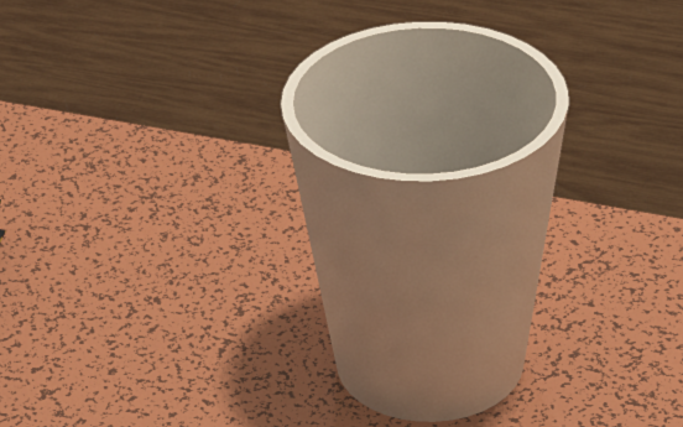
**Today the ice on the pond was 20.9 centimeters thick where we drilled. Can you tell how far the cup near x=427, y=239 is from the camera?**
64.4 centimeters.

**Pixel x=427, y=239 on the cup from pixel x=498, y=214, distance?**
1.8 centimeters.

